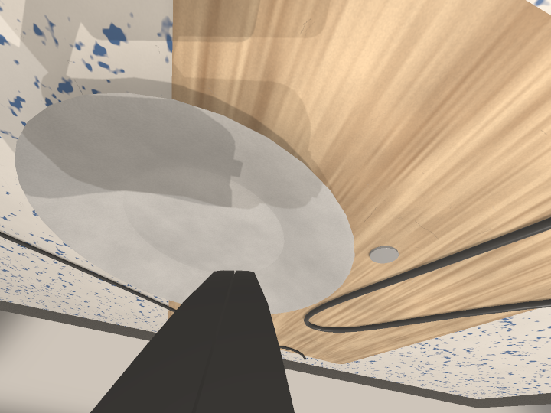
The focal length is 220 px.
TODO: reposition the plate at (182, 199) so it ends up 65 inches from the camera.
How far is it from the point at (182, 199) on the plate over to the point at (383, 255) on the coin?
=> Straight-line distance, the point at (182, 199) on the plate to the point at (383, 255) on the coin: 5.5 inches.
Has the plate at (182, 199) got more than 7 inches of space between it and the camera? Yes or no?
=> no
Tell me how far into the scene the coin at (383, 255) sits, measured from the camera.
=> Relative to the camera, the coin at (383, 255) sits at a depth of 6.1 inches.
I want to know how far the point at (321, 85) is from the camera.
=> In camera coordinates, the point at (321, 85) has a depth of 3.5 inches.
